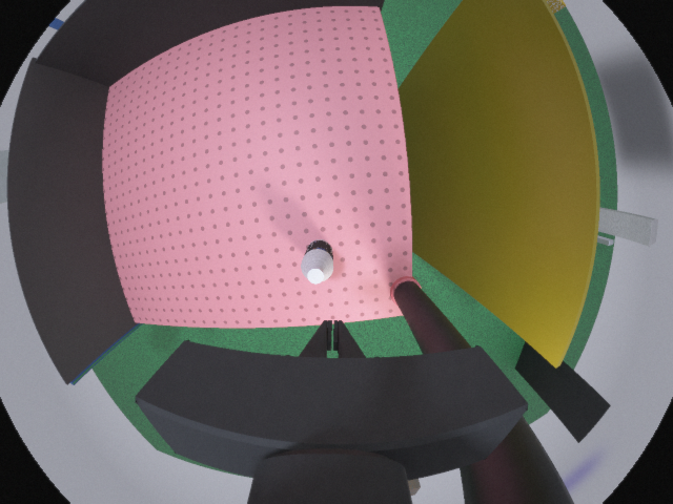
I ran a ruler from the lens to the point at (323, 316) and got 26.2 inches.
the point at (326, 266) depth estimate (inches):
18.3
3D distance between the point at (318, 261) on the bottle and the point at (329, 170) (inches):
10.1
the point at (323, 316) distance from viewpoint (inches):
26.2
